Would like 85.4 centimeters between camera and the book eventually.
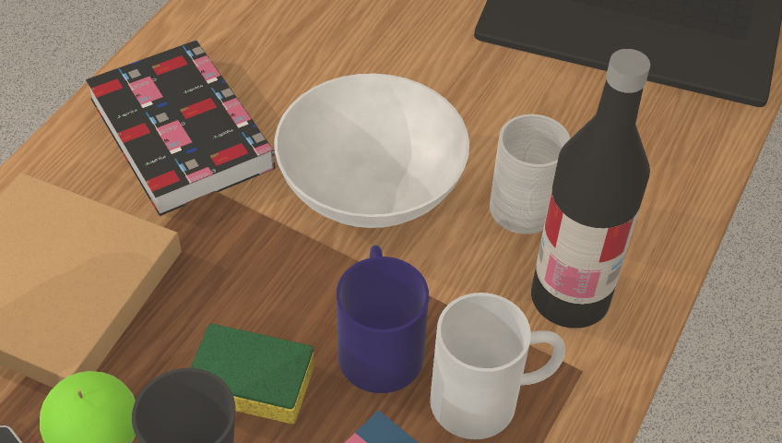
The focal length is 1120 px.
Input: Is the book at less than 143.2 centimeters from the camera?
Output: yes
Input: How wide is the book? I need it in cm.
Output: 13.2 centimeters
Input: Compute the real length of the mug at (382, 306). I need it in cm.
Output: 12.6 centimeters
